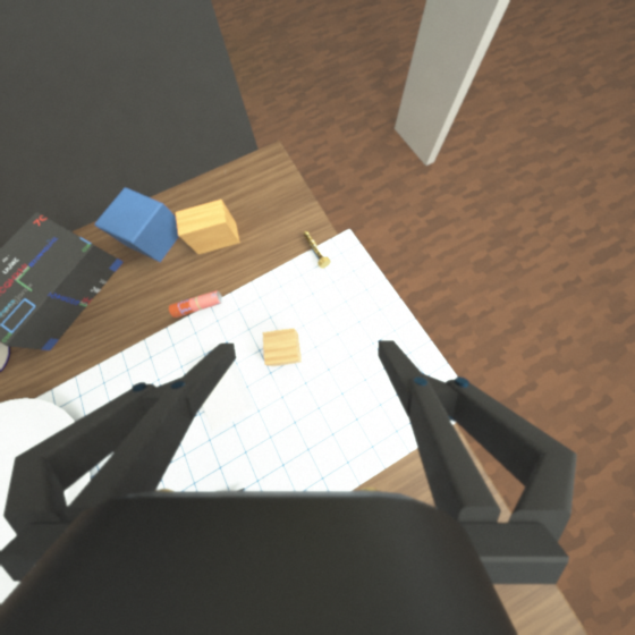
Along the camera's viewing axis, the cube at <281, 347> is 19.6 cm out.
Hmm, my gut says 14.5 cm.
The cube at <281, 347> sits 19.6 cm from the camera.
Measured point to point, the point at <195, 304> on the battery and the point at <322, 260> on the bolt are 13.7 cm apart.
